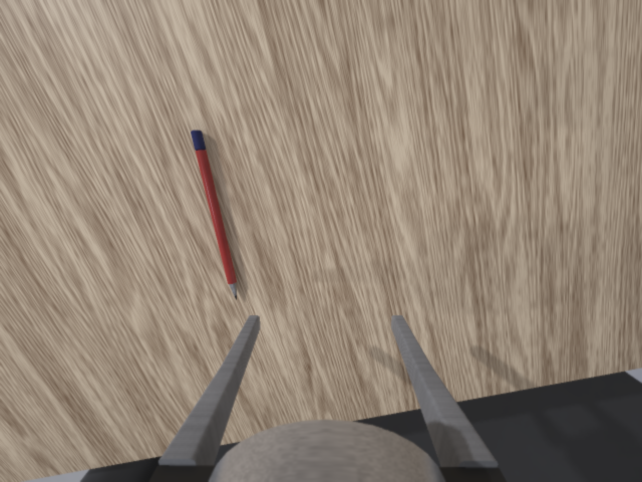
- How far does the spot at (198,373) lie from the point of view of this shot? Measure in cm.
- 25.3 centimetres
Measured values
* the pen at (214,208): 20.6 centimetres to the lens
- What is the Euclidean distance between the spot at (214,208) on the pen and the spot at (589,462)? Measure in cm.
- 67.6 centimetres
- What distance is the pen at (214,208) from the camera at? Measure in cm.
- 20.6 centimetres
